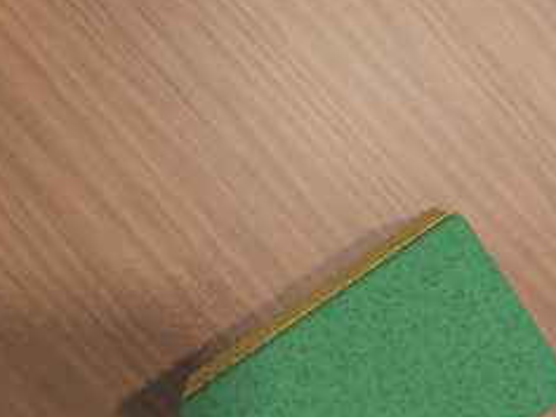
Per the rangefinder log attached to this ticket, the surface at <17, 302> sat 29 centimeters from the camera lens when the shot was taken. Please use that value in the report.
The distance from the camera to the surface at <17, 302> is 29 centimeters.
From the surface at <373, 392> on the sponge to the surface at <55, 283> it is 9.9 centimeters.
